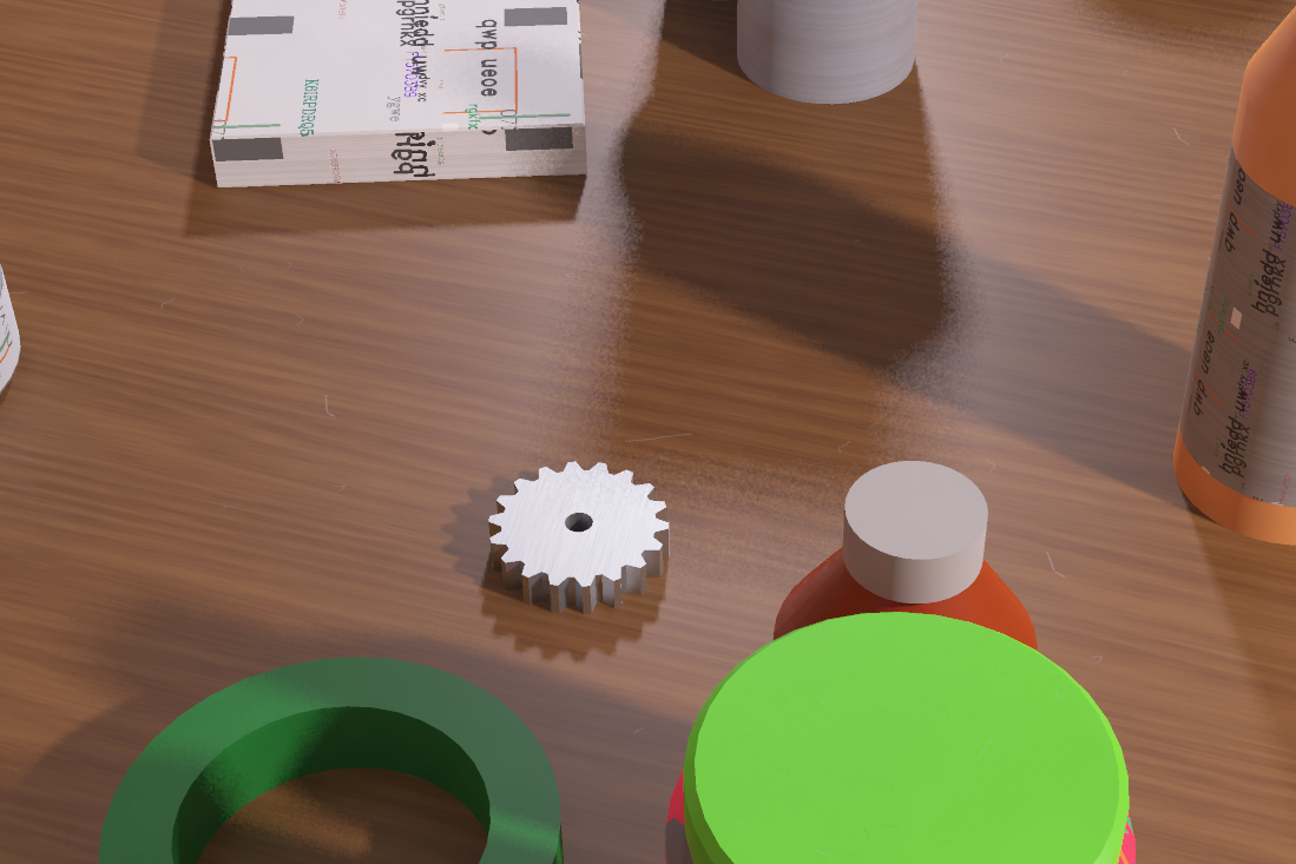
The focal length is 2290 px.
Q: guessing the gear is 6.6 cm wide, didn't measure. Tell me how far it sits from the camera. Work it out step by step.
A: Real span ≈ 5.0 cm
Edge pixels: (491, 544), (667, 531)
Span in pixels = √((667 − 491)² + (544 − 531)²) = 176 px
Distance from the camera = focal length × real span ÷ span in pixels = 2290 × 5.0 ÷ 176 = 65.1 cm
